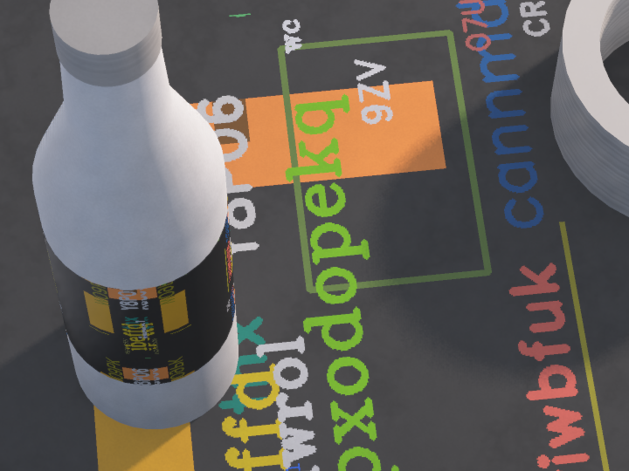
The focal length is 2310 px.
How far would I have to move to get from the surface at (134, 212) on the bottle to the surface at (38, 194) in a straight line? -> 3.7cm
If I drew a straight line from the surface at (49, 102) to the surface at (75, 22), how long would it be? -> 25.9cm
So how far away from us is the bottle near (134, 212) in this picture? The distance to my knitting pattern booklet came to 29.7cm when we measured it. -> 69.4cm
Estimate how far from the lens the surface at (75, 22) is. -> 63.5cm
